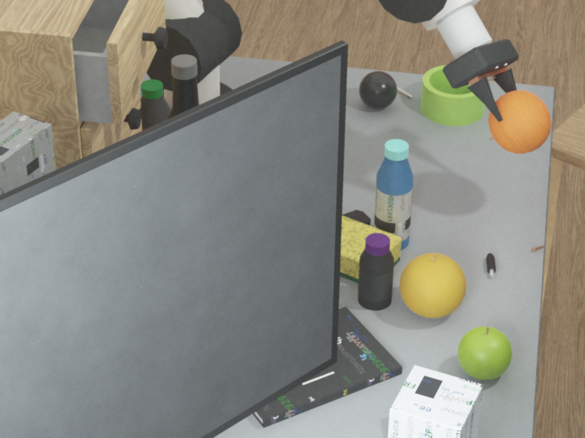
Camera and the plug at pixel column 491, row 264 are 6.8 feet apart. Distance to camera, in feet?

6.8 feet

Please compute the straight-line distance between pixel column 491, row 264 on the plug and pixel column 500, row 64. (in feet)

0.9 feet

